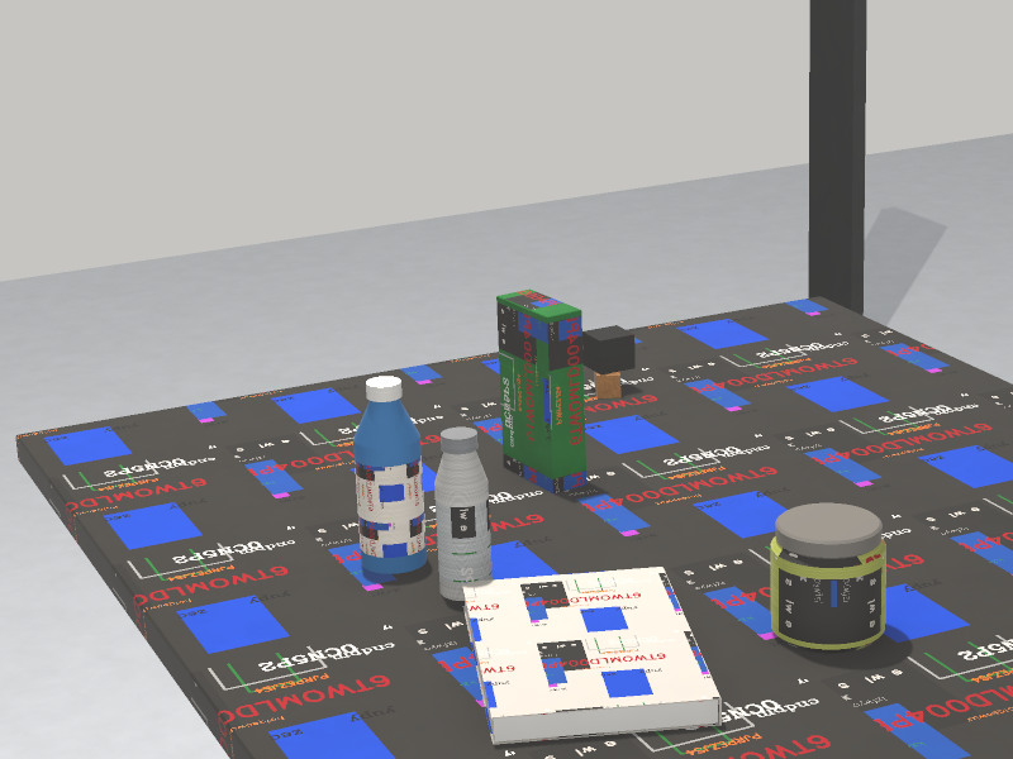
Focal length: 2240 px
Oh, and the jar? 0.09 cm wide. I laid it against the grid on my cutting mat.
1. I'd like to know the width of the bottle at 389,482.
0.05 m
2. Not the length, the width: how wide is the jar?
Roughly 0.09 m. The 0.09 cm figure must have the wrong number or unit.
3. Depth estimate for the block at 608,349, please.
2.31 m
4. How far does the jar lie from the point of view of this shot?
1.7 m
